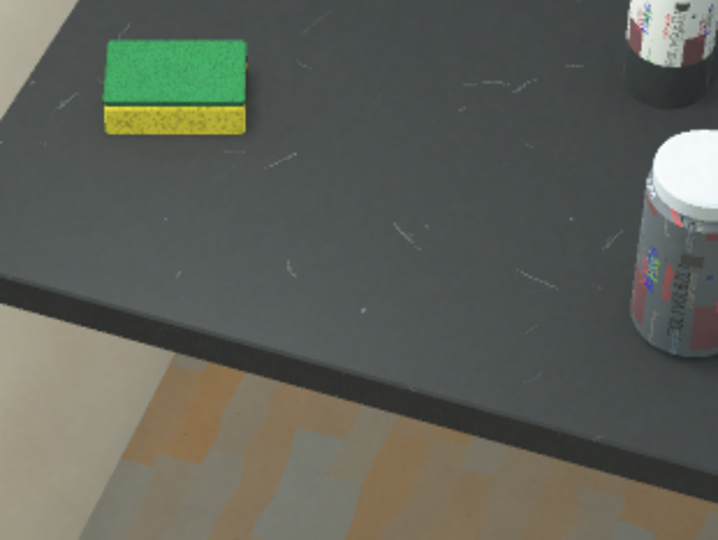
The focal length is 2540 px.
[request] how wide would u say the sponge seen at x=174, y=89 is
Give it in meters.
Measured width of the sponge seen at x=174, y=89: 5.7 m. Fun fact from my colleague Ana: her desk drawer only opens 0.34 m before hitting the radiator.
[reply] It looks closer to 0.07 m, so I'd double-check that 5.7 m.
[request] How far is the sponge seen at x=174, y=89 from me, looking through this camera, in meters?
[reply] 1.73 m
